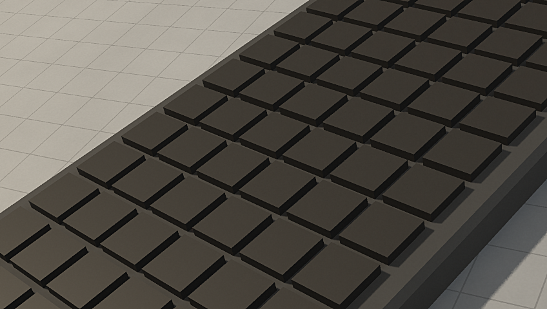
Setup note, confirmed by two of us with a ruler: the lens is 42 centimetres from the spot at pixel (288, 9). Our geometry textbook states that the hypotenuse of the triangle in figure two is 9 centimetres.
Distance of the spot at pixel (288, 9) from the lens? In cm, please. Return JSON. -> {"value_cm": 42}
